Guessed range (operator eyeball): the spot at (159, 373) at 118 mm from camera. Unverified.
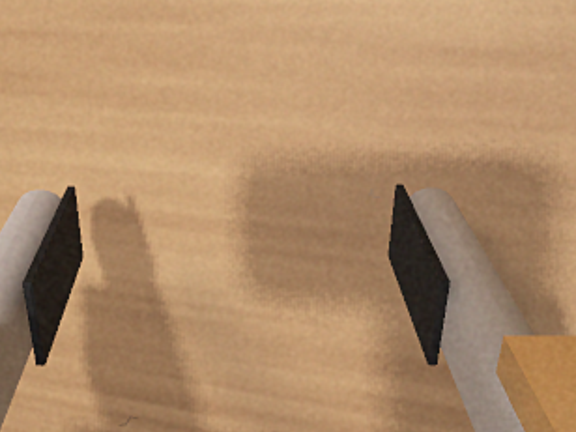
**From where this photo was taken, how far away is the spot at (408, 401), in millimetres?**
It's about 151 mm away.

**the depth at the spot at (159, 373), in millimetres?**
Looks like 164 mm.

